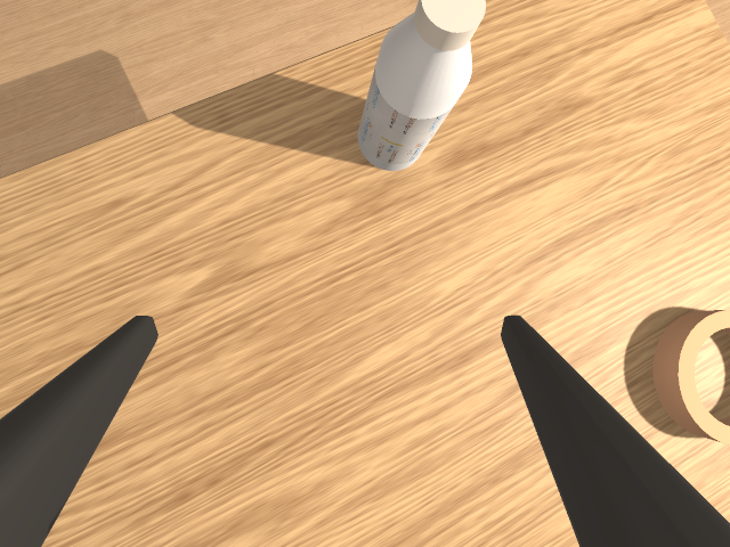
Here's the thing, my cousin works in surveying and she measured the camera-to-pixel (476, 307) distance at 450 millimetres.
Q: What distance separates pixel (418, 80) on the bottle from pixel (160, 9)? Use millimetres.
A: 1875 millimetres
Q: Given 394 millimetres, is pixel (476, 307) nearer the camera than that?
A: No
